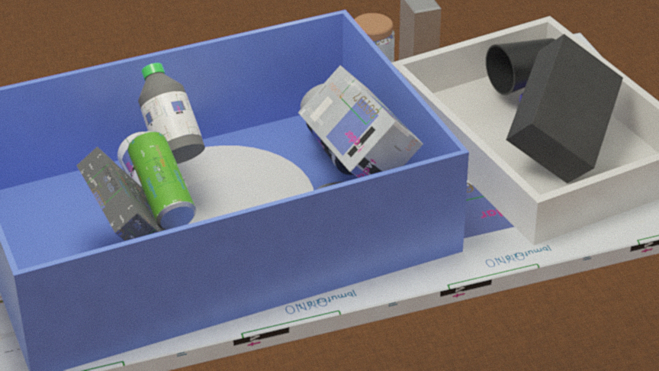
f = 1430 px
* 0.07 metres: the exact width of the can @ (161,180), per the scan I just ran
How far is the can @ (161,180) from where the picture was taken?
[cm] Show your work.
Actual span = 7.0 cm (given)
Edges: (143, 187), (180, 171)
Span in the image = √((180 − 143)² + (187 − 171)²) = 40 px
Depth = focal length × actual span / span in the image = 1430 × 7.0 / 40 = 250.2 cm
